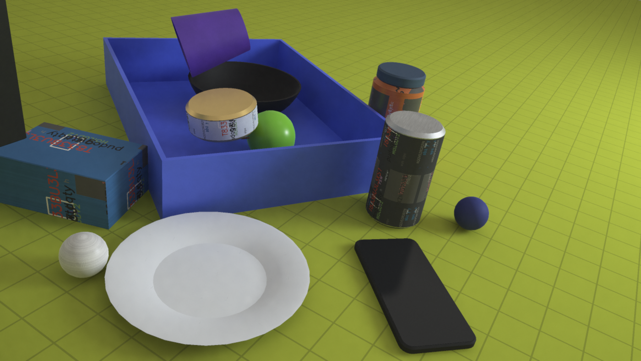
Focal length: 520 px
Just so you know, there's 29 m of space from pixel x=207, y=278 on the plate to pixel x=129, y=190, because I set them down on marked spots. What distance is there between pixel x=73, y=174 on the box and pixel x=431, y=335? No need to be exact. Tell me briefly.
It comes to 0.36 m.
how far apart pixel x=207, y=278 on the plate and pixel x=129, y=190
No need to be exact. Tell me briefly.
That 29 m doesn't fit this picture. I'd estimate 0.14 m.
